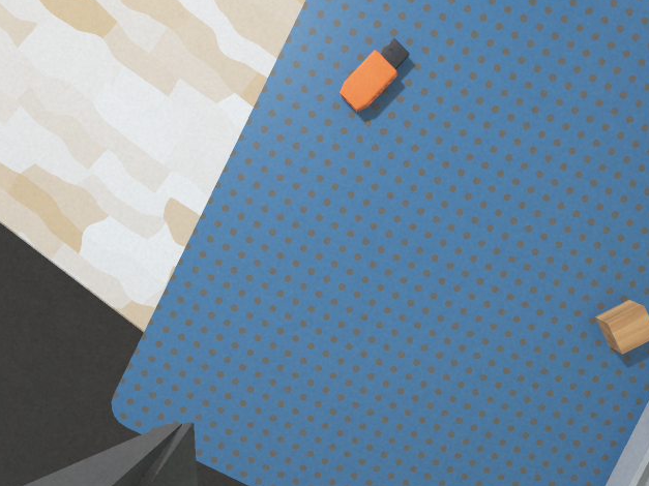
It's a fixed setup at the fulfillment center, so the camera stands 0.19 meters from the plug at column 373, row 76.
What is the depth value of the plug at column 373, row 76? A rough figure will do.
0.19 meters
